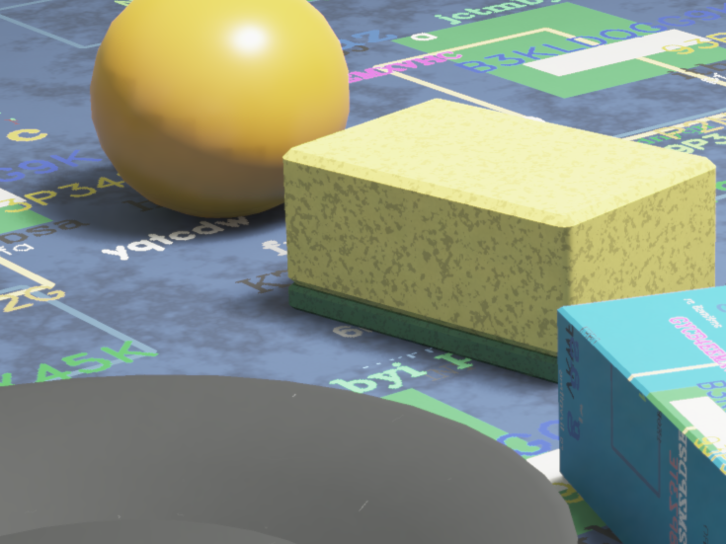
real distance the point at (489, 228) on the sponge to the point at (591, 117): 7.9 inches
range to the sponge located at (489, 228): 27.9 inches
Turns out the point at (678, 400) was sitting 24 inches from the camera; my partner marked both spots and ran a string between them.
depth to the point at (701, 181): 29.3 inches
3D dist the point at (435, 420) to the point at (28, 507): 3.3 inches
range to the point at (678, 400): 24 inches
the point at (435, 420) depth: 25.6 inches
